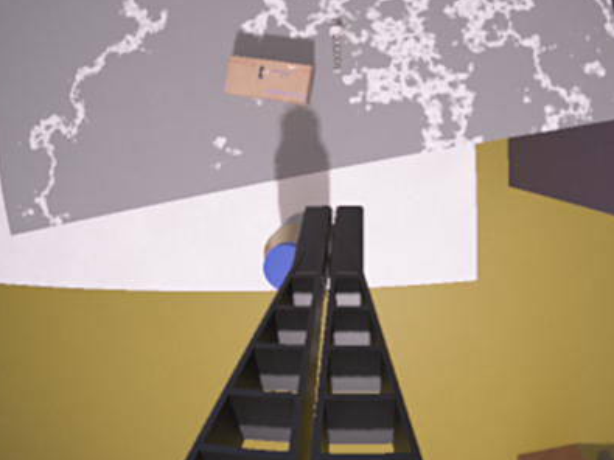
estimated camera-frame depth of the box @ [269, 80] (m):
0.34
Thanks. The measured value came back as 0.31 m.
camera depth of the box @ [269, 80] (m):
0.31
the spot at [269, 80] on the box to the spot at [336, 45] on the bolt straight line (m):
0.06
